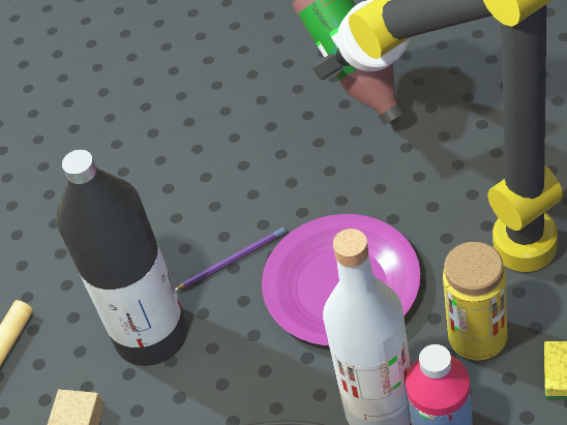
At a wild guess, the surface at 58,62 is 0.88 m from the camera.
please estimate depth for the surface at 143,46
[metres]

1.77 m

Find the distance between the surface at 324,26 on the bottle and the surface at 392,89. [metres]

0.11 m

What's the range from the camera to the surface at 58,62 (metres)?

1.77 m

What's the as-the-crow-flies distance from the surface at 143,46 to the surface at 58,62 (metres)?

0.12 m

